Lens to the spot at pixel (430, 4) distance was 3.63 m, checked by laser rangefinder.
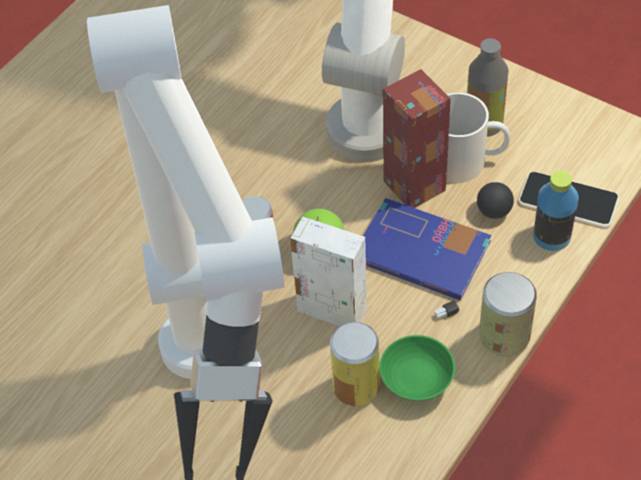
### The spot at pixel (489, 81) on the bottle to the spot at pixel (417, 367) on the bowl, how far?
Straight line: 0.47 m.

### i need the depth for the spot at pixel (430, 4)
3.63 m.

